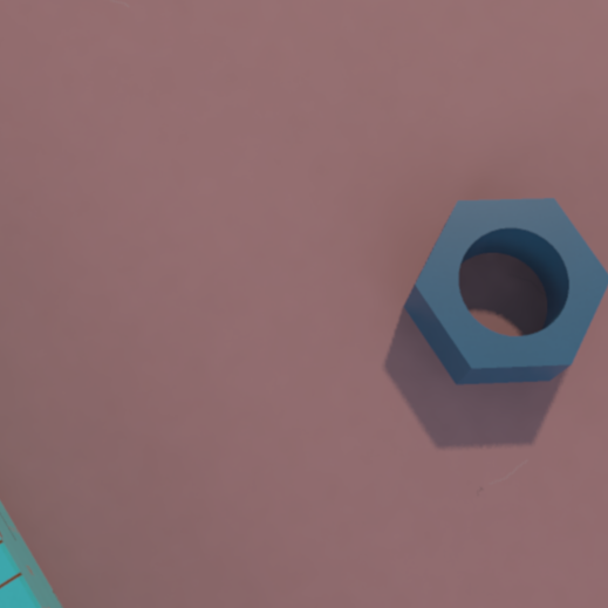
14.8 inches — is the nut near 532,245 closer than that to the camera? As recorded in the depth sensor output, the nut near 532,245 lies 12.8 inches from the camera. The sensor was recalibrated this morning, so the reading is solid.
yes
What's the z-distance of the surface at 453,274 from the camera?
12.3 inches.
